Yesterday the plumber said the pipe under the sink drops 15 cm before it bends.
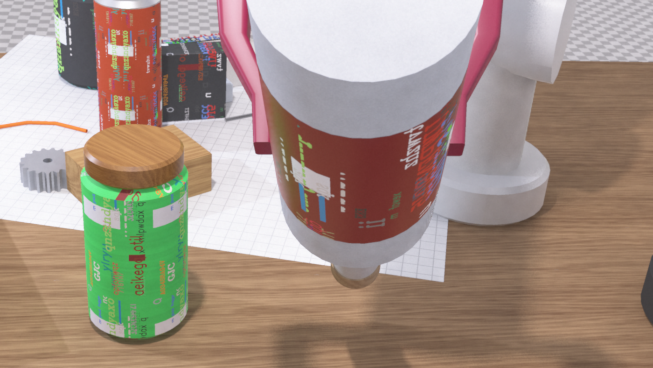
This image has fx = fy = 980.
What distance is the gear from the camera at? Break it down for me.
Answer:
Actual size ≈ 3.5 cm
Edge pixels: (20, 172), (65, 169)
Size in the image = √((65 − 20)² + (172 − 169)²) = 45 px
Depth = focal length × actual size / size in the image = 980 × 3.5 / 45 = 76.2 cm
